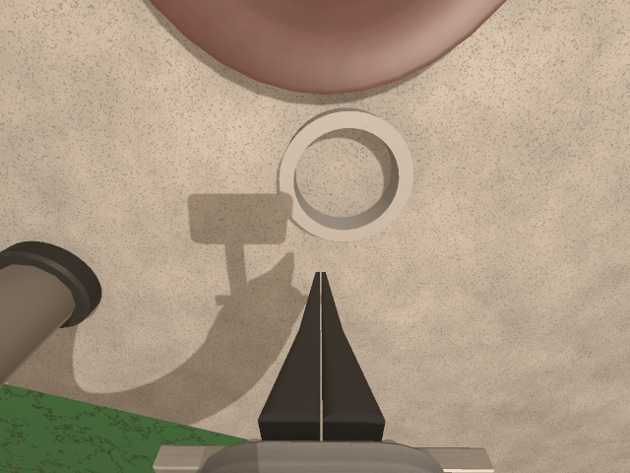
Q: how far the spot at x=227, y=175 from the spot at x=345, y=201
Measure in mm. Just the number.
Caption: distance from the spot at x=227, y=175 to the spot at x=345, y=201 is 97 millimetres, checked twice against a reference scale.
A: 97
